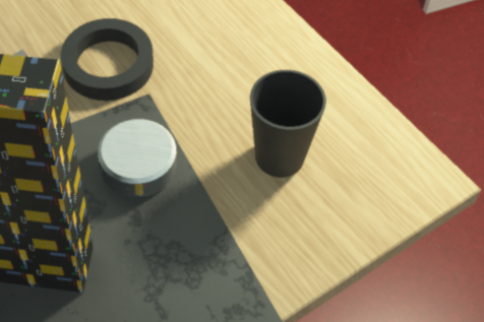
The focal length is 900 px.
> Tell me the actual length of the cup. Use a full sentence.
The span of the cup along its longest direction is 0.12m.
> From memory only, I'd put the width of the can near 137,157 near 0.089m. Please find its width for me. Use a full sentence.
Measured across, the can near 137,157 comes to 0.082m.
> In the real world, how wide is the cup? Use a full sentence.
The width of the cup is 0.067m.
